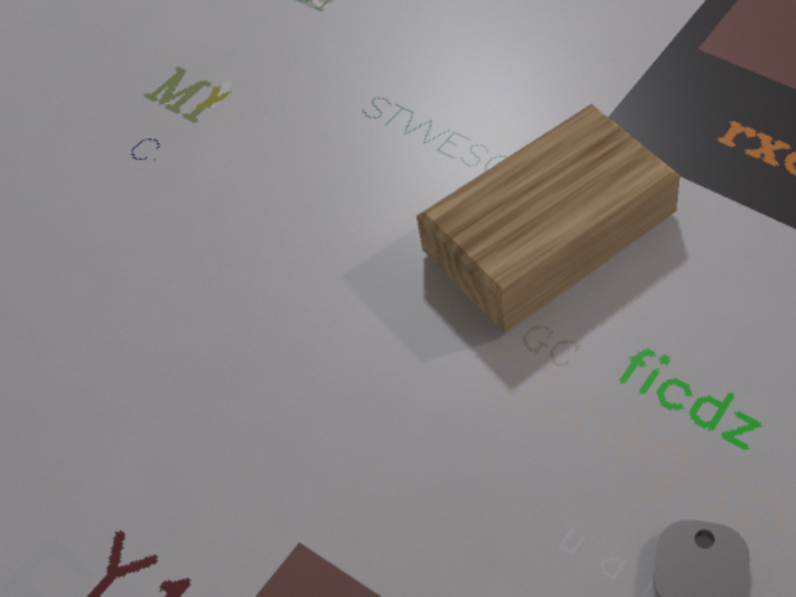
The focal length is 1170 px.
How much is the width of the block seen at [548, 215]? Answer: 3.3 centimetres
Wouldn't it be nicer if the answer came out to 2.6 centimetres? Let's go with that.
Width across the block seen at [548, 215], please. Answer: 3.3 centimetres
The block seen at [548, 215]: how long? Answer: 5.4 centimetres
